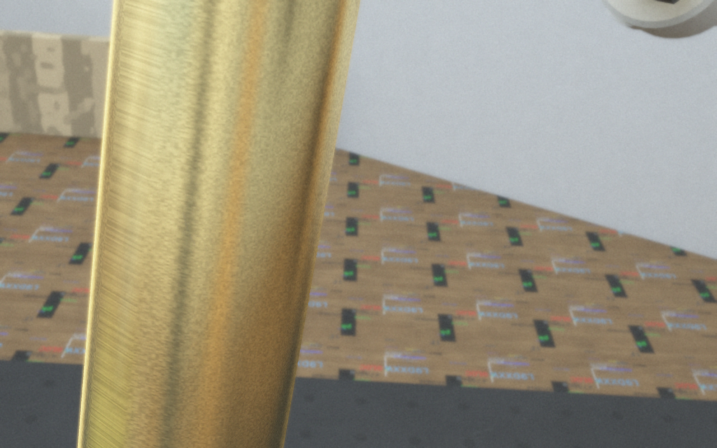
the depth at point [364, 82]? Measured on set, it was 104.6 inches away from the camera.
104.6 inches
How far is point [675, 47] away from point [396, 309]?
approximately 38.6 inches
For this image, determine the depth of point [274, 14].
approximately 5.3 inches
